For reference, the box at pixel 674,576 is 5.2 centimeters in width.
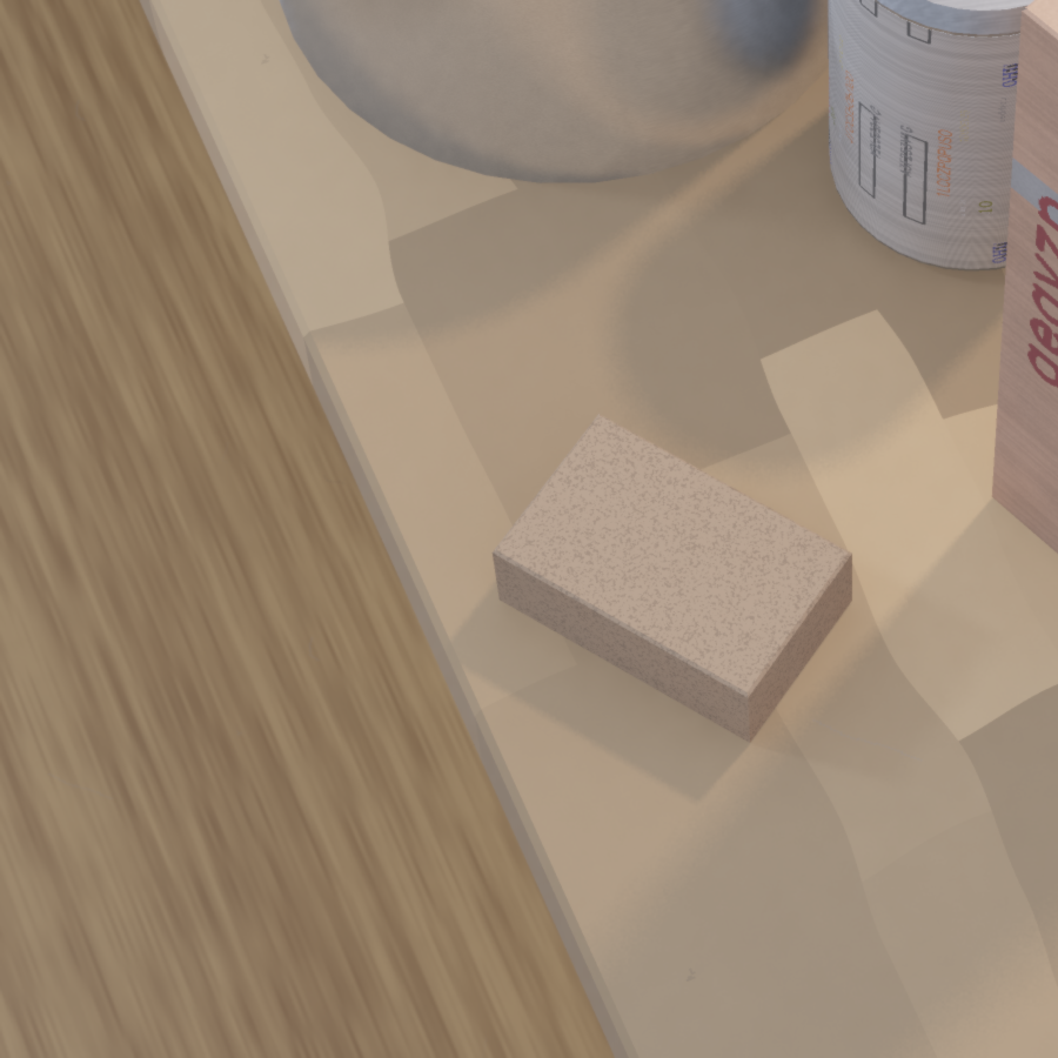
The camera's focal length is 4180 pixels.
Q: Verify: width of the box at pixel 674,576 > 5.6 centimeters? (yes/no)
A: No.
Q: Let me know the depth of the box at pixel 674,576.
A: 101 centimeters.
